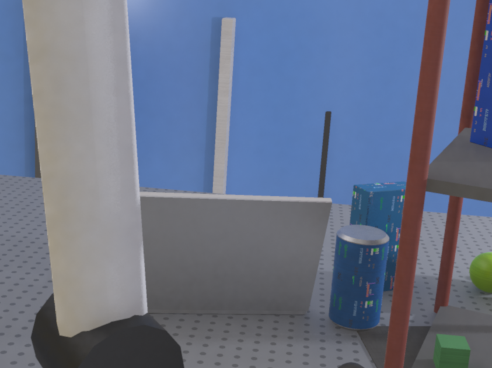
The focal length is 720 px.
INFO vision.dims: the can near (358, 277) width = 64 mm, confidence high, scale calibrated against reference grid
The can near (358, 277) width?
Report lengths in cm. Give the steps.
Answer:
Actual size ≈ 6.4 cm (from the question)
So the width is 6.4 cm.
